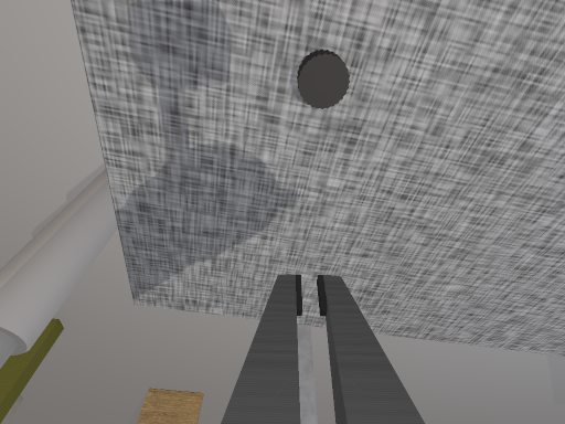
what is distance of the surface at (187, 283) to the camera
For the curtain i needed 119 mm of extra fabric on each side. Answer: Roughly 310 mm
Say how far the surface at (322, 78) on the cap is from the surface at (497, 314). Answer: Roughly 350 mm
